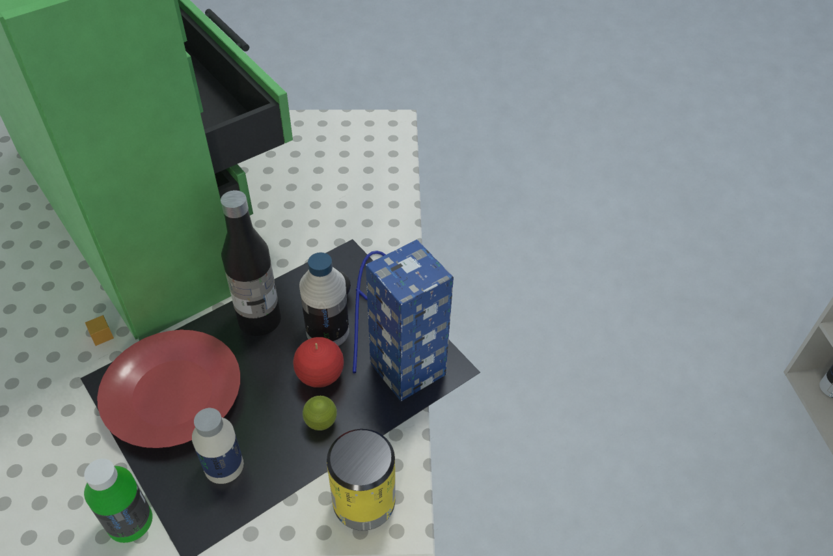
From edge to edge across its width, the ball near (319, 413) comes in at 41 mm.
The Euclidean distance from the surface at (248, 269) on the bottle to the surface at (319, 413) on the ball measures 200 mm.
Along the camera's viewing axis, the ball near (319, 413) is 959 mm out.
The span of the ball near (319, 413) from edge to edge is 41 mm.
